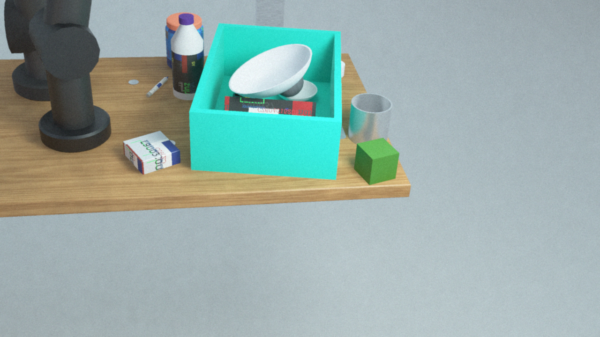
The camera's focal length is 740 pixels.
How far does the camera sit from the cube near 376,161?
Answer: 1.29m.
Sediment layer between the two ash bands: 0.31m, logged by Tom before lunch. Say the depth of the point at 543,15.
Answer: 4.42m.
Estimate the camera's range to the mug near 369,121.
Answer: 1.39m.
